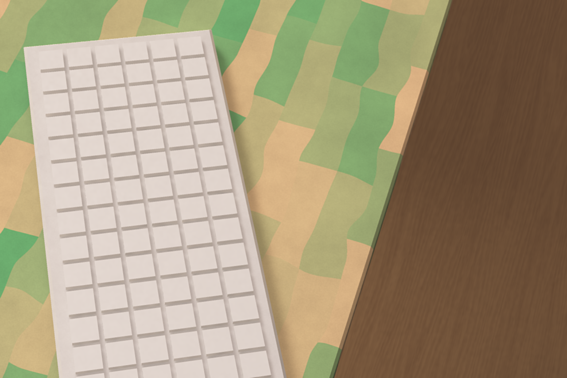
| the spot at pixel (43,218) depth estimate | 80.6 centimeters. |
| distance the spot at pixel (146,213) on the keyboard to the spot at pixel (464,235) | 95.3 centimeters. |
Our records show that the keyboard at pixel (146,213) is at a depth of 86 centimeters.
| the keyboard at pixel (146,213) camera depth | 86 centimeters. |
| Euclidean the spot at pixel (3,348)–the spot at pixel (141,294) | 9.2 centimeters. |
